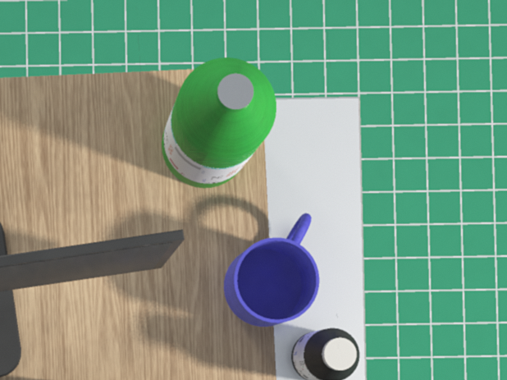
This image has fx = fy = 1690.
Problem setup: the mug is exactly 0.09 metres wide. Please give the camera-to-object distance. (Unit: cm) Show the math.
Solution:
Real size ≈ 9.0 cm (from the question)
Opposite edges: (230, 308), (312, 258)
Apparent size = √((312 - 230)² + (308 - 258)²) = 96 px
Distance from the camera = focal length × real size / apparent size = 1690 × 9.0 / 96 = 158.4 cm
